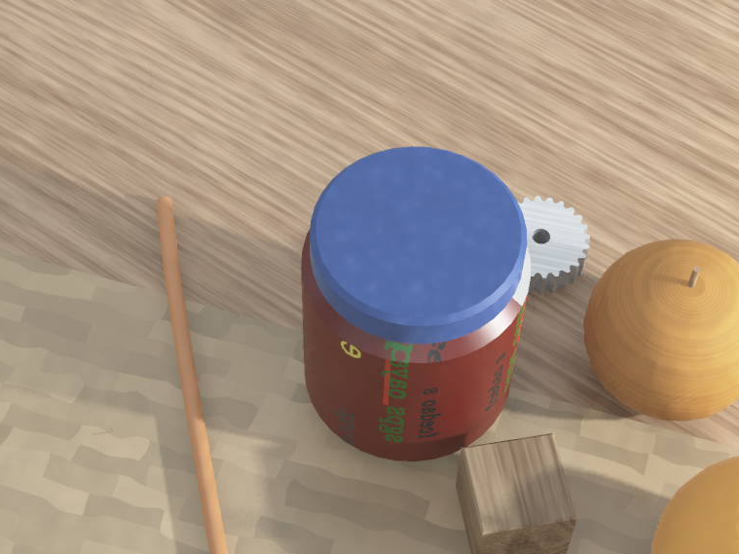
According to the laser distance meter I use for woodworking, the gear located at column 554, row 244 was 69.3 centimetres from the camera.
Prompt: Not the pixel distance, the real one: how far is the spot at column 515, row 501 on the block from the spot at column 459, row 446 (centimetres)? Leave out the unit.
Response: 4.8

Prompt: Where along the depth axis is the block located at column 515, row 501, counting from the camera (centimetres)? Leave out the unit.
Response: 60.3

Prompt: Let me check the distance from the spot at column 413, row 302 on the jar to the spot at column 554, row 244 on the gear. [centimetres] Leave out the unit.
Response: 14.5

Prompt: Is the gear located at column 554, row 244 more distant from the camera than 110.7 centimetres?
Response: no

